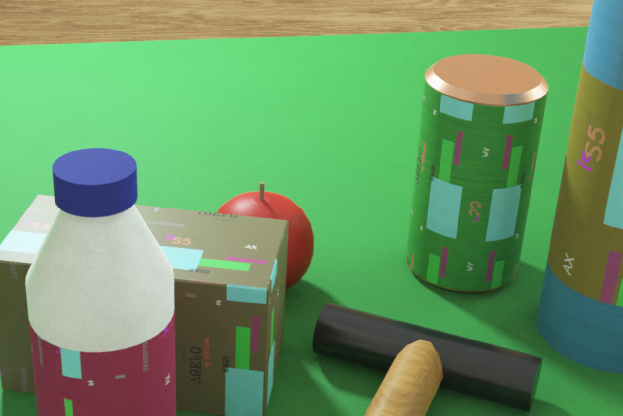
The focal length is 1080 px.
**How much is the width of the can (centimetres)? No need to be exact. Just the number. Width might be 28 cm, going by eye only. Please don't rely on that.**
6

